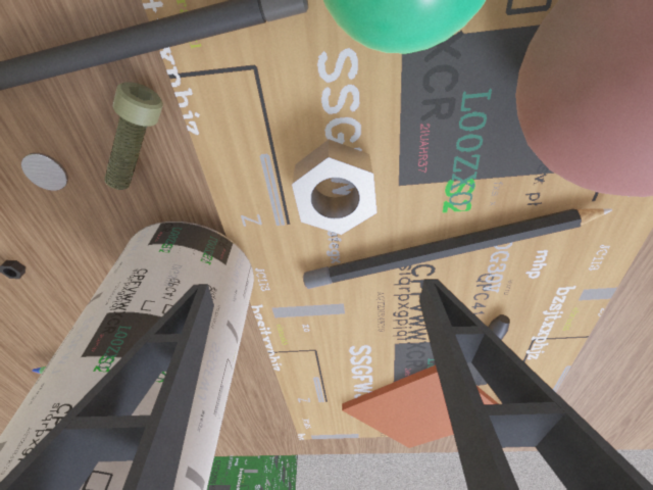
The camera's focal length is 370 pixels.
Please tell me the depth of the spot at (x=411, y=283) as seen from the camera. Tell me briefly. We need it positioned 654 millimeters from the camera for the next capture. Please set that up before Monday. Estimated at 205 millimeters.
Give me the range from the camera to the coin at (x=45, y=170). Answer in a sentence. The depth is 162 millimeters.
